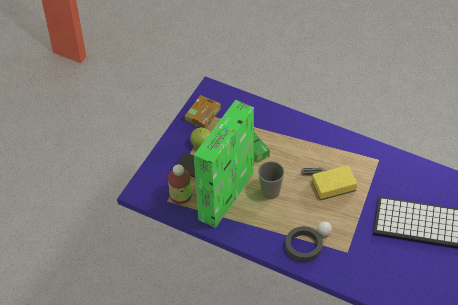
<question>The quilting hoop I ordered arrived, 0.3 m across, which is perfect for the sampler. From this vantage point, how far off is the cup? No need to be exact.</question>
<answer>3 m</answer>
